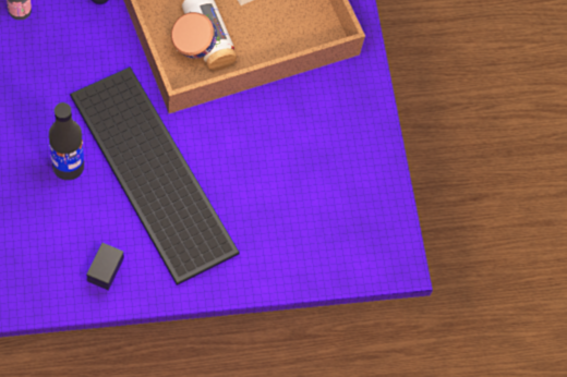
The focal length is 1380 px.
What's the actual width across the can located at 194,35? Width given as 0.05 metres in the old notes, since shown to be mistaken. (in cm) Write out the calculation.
Distance from the camera ~ 263.0 cm
Opposite edges: (178, 19), (210, 51)
Apparent size = sqrt((210 - 178)**2 + (51 - 19)**2) = 45 px
Physical size = distance from the camera * apparent size / focal length = 263.0 * 45 / 1380 = 8.6 cm
